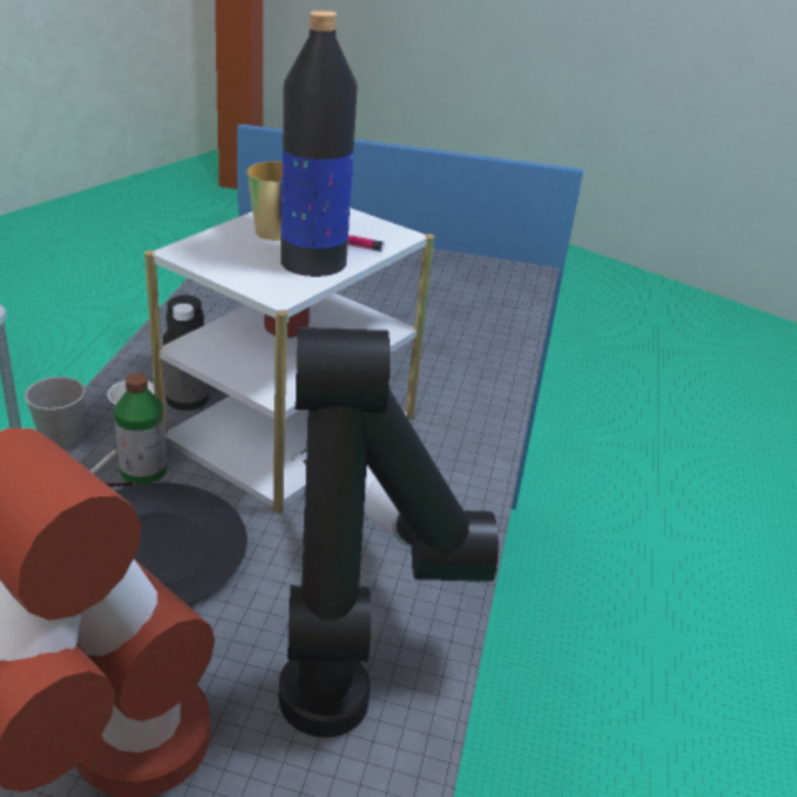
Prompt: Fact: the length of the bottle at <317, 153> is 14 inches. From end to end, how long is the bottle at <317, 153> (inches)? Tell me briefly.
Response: I'll go with the given 14 inches.

